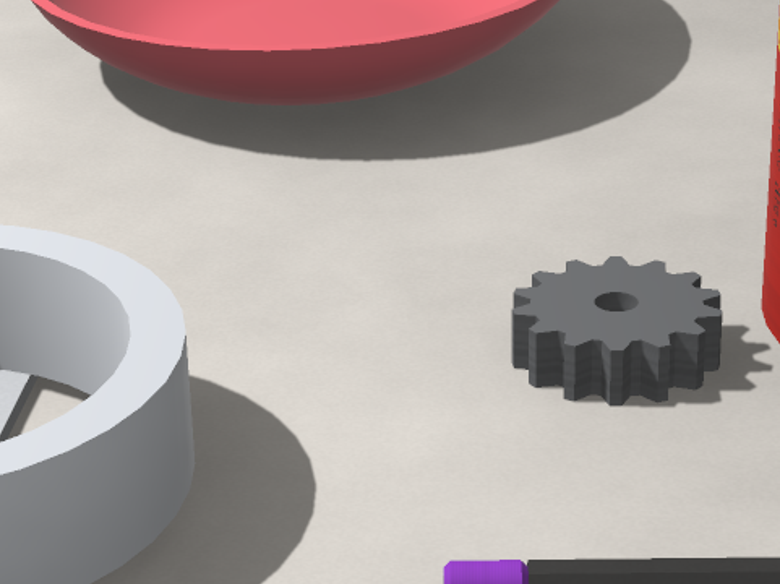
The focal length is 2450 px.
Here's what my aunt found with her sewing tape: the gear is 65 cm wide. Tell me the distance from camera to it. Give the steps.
65 cm can't be right, so I'll go by the picture.
True size ≈ 3.5 cm
Opposite edges: (513, 330), (720, 330)
Size in pixels = 720 - 513 = 207 px
Distance = focal length · true size / size in pixels = 2450 · 3.5 / 207 = 41.4 cm
